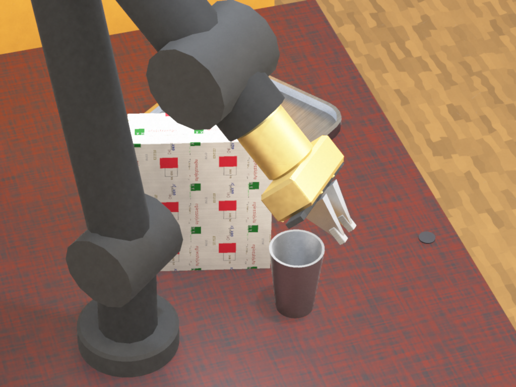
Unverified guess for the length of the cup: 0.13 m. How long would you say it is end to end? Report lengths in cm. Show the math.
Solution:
Distance from the camera: about 217.3 cm
Edges: (296, 230), (296, 318)
Span in the image = 318 - 230 = 88 px
Focal length: about 1800 px
Real span = distance from the camera * span in the image / focal length = 217.3 * 88 / 1800 = 10.6 cm
